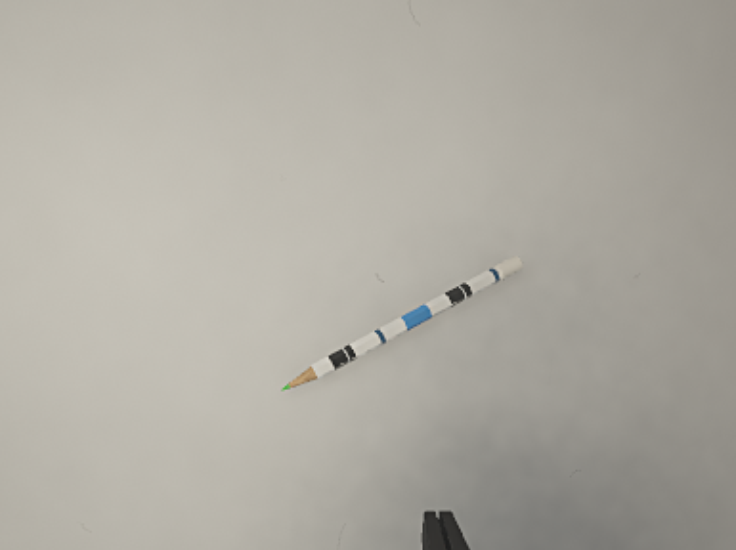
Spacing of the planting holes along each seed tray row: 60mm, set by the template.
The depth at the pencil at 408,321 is 212mm.
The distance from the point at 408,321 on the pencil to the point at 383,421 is 51mm.
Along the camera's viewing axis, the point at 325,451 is 208mm out.
